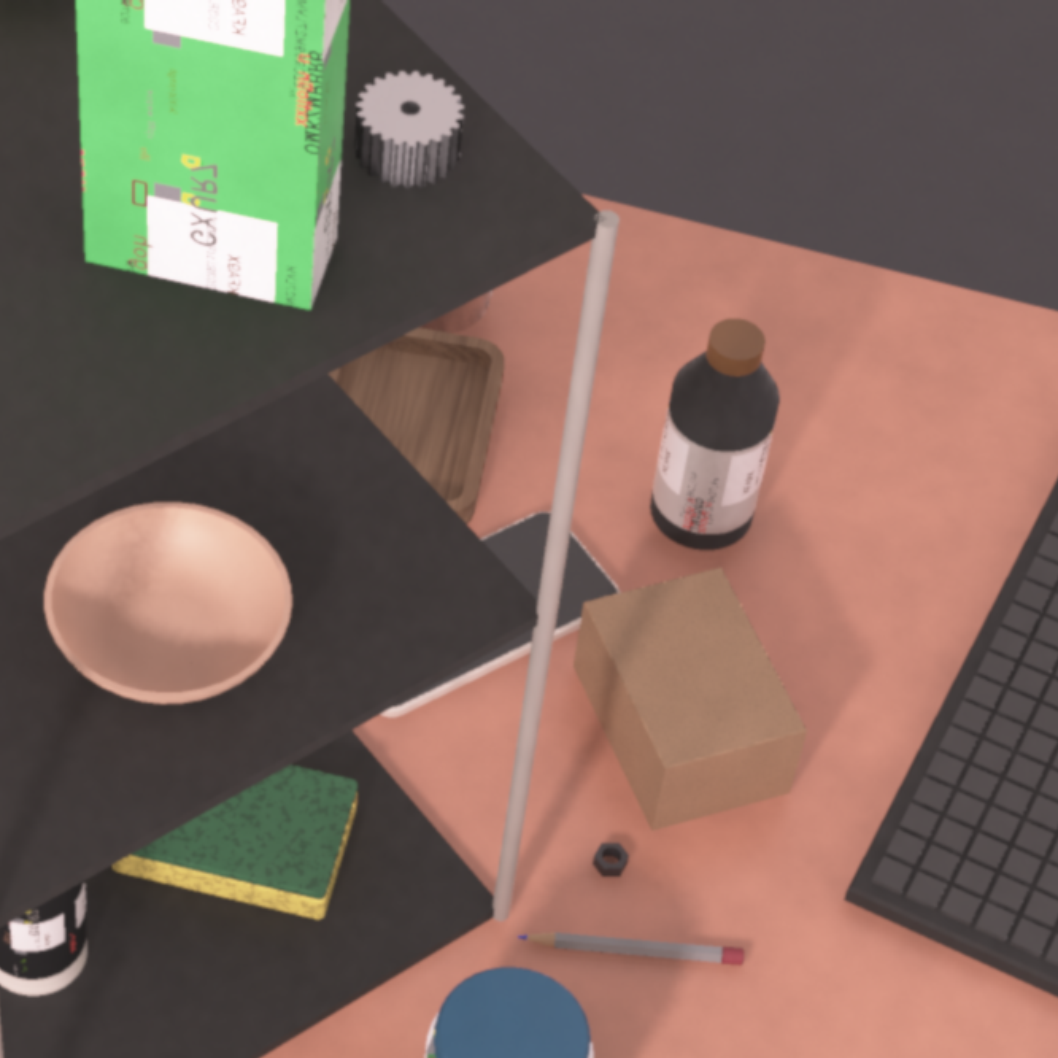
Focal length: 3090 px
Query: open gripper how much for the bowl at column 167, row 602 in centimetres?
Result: 10.8
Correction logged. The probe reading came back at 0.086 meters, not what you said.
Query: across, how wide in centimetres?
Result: 8.6
